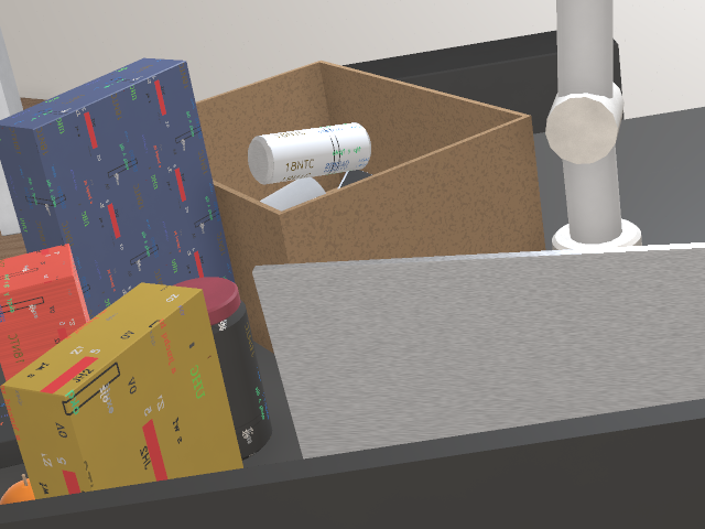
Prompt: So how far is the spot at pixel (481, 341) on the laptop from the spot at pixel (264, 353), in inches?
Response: 16.5 in

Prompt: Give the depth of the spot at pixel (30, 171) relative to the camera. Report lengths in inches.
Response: 44 in

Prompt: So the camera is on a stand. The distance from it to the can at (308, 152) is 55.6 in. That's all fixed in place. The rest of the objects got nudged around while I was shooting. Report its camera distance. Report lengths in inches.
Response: 55.6 in

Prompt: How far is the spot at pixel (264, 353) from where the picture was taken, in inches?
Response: 51.3 in

